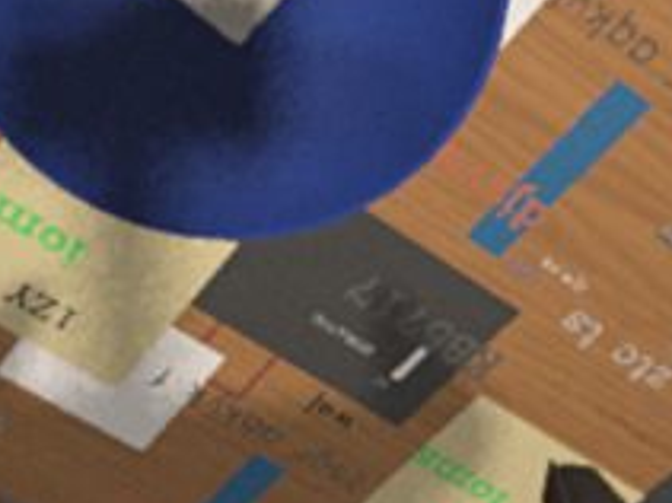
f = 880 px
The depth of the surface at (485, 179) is 372mm.
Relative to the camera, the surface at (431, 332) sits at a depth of 415mm.
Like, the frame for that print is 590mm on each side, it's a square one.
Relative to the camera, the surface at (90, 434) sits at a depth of 444mm.
